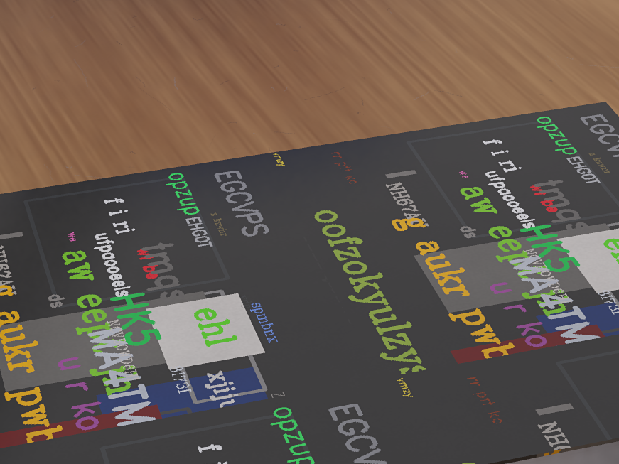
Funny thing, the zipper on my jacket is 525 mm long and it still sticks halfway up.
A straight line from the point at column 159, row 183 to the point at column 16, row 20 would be 146 mm long.
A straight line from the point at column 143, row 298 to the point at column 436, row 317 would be 74 mm long.
